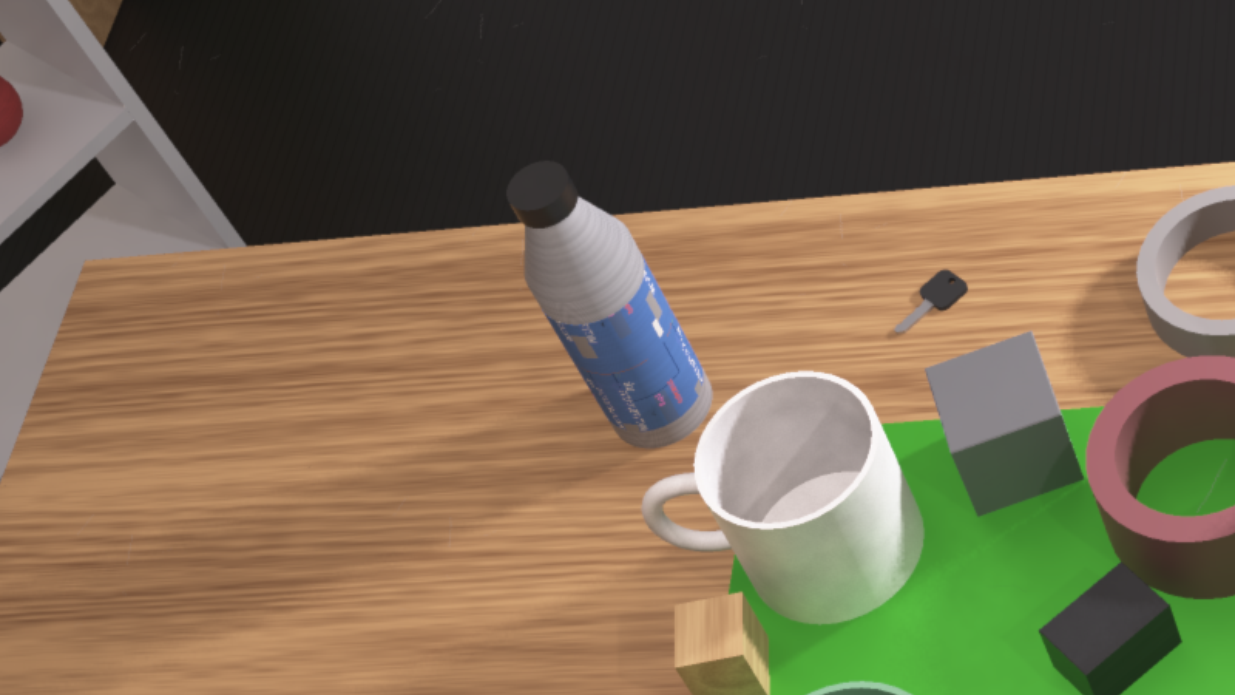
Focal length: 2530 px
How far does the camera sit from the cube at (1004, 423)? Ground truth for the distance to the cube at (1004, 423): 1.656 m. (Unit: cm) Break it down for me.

Distance from the camera = 165.6 cm (your figure)
So the depth is 165.6 cm.
